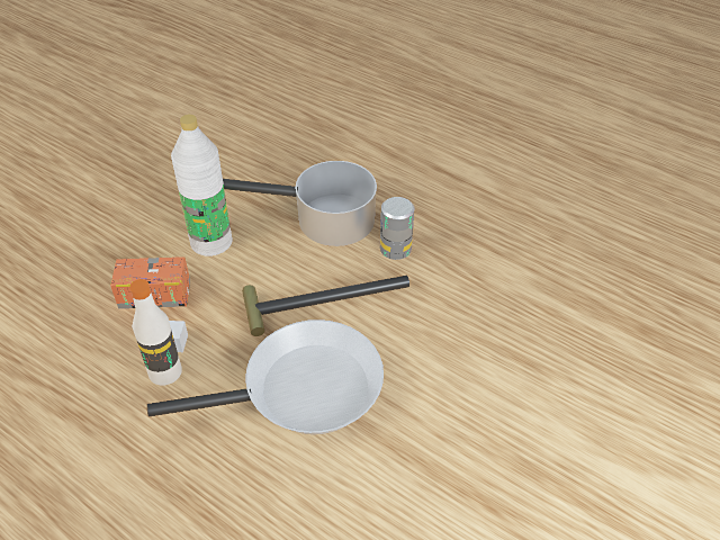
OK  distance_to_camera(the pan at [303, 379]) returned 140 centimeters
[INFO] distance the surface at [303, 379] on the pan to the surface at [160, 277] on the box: 35 centimeters.
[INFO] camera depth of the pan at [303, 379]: 140 centimeters.
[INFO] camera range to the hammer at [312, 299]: 151 centimeters.
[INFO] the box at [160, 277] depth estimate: 148 centimeters.
